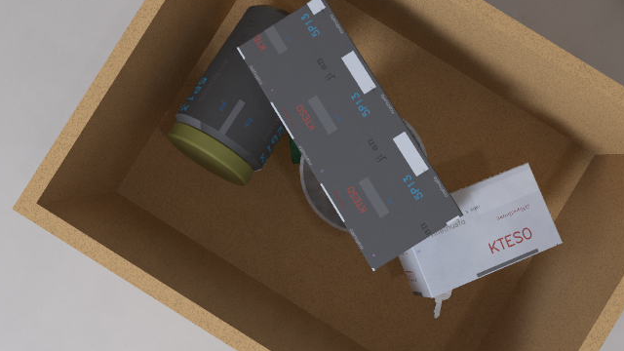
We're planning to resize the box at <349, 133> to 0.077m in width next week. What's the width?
0.074m

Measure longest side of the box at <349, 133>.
0.19m

